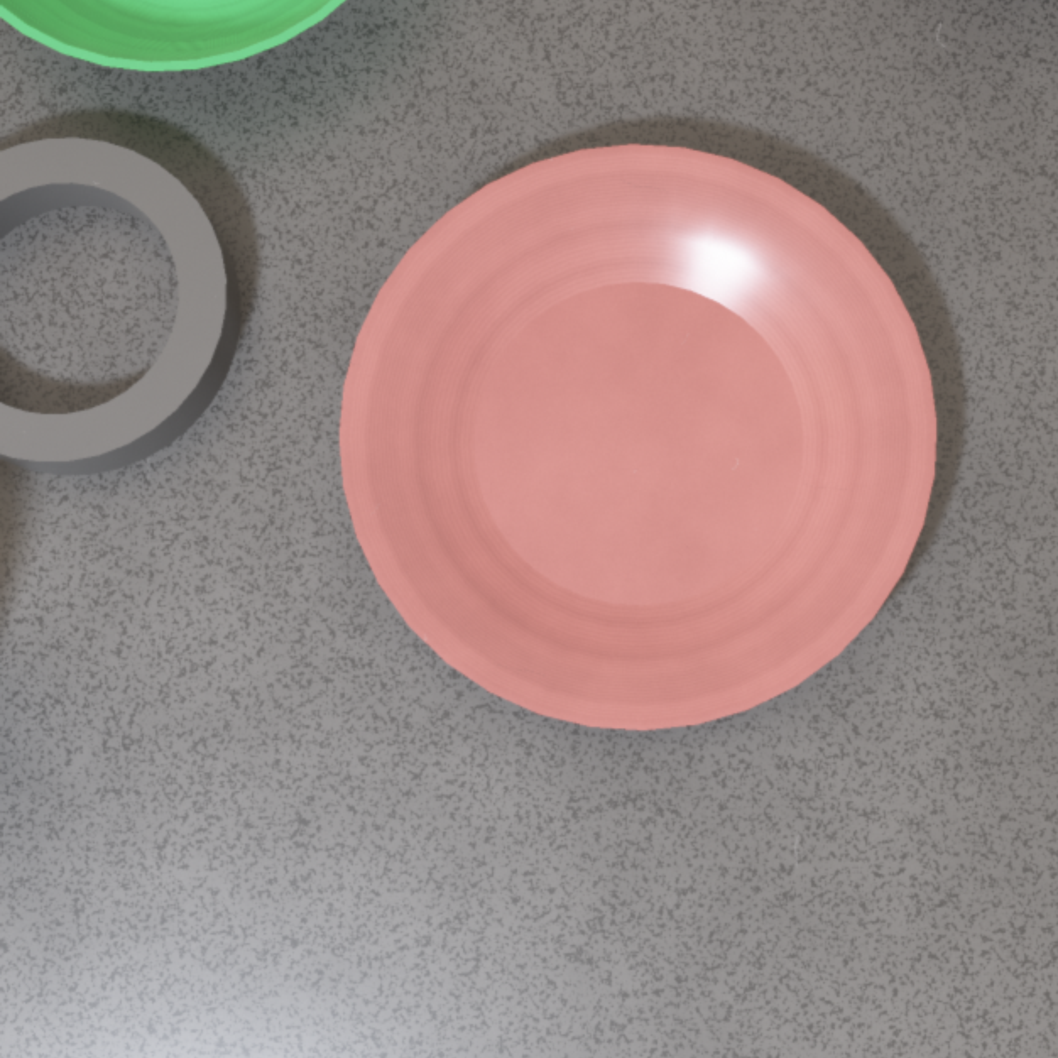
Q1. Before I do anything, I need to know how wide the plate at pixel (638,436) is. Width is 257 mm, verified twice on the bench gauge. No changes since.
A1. 257 mm

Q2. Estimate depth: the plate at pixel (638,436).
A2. 937 mm

